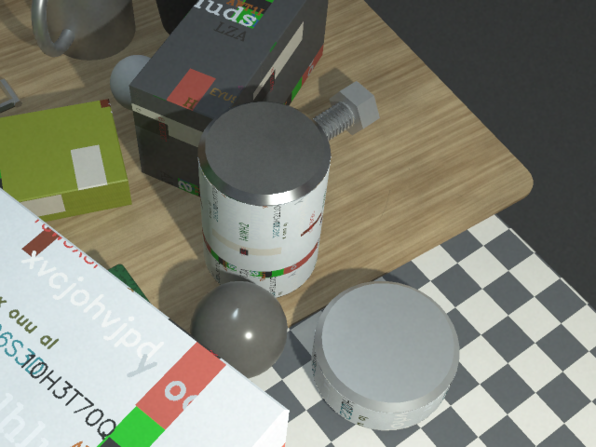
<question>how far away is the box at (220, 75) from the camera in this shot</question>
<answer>55.1 cm</answer>
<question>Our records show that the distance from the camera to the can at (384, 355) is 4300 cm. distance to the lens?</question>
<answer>About 51.1 cm, going by the photo. Is 4300 cm a typo?</answer>
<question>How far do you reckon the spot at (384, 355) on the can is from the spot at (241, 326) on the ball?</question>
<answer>8.5 cm</answer>
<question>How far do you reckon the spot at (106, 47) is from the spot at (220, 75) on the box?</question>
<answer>15.6 cm</answer>
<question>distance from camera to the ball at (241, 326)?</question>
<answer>49.2 cm</answer>
